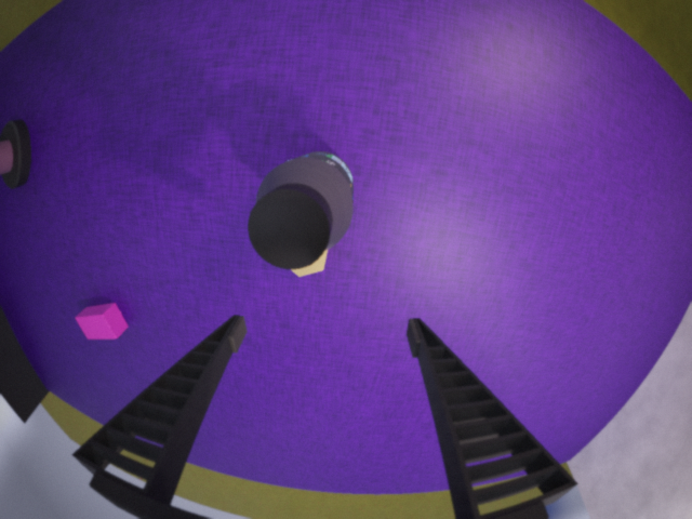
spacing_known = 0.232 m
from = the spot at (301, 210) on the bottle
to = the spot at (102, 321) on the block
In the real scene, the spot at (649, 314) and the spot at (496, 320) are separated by 0.241 m, point to point.
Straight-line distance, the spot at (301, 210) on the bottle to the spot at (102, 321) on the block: 0.232 m.
